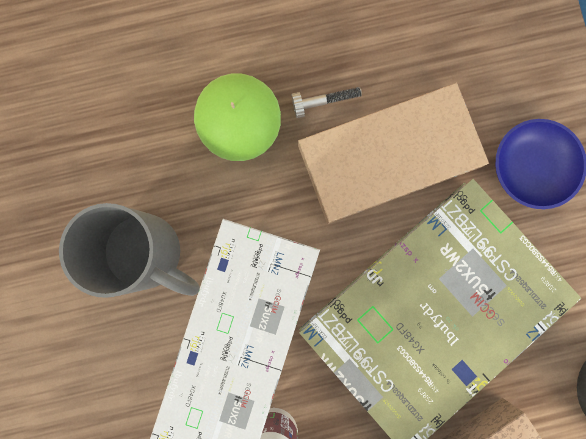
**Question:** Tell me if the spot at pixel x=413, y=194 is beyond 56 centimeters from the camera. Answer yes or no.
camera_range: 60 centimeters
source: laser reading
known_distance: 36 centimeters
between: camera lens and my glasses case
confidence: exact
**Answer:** Yes.

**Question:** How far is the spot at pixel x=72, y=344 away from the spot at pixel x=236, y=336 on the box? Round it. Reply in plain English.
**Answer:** Between the spot at pixel x=236, y=336 on the box and the spot at pixel x=72, y=344, the distance is 30 centimeters.

